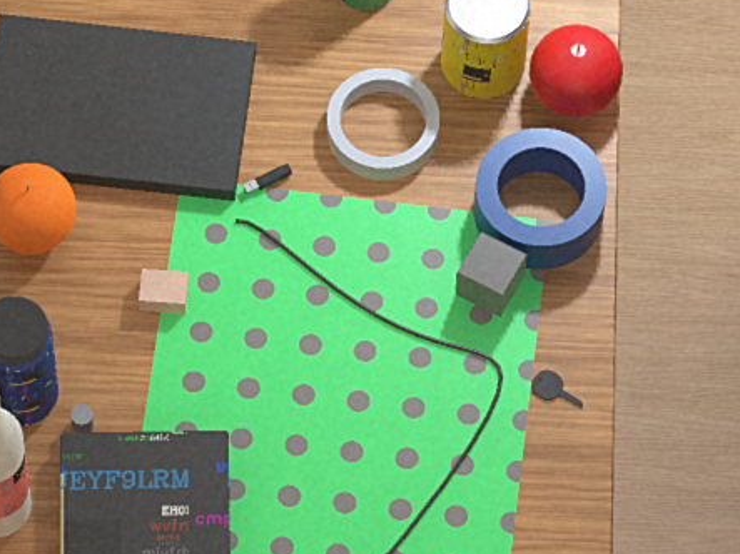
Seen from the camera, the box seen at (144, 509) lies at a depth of 3.95 m.
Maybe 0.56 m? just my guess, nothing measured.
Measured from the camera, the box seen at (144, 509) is 3.95 m away.
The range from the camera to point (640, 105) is 4.83 m.
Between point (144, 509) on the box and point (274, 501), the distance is 0.11 m.
